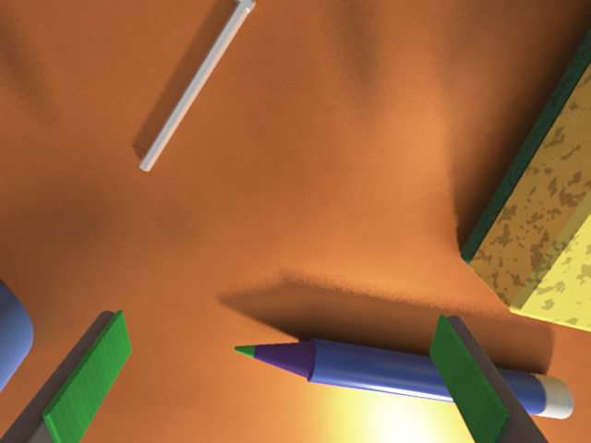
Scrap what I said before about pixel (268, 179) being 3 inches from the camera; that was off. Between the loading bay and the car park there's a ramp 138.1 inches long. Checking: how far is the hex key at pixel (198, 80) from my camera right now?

3.6 inches

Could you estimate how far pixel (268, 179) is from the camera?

4.3 inches

